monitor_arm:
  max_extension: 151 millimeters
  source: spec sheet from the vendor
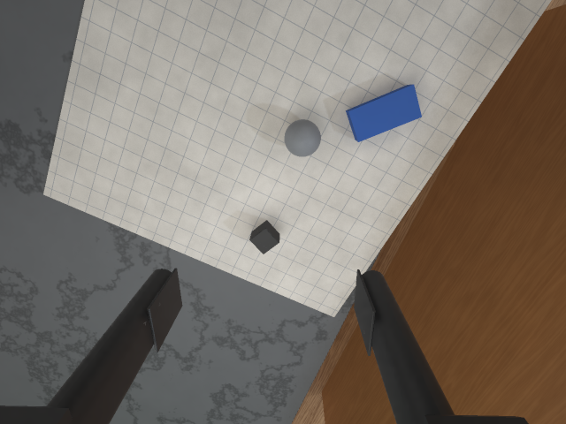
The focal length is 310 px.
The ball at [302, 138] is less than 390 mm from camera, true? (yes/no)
yes

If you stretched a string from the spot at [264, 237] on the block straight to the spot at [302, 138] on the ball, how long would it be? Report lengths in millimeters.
~137 mm

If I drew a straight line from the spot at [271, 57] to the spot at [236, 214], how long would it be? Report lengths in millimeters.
~198 mm

